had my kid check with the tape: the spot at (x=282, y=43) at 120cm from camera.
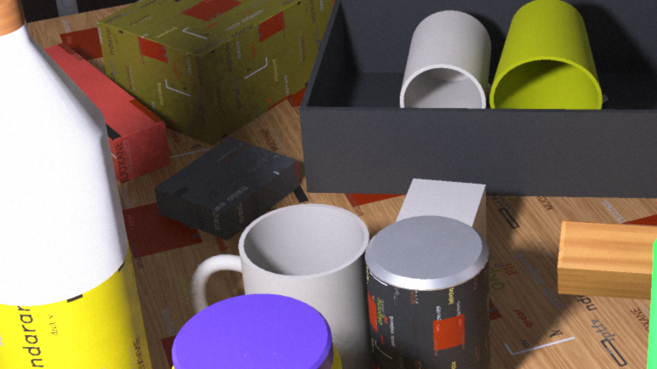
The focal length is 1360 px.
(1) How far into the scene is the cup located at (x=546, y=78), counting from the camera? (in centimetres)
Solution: That's 111.5 cm.
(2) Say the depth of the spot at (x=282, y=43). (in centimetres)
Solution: The depth is 120 cm.
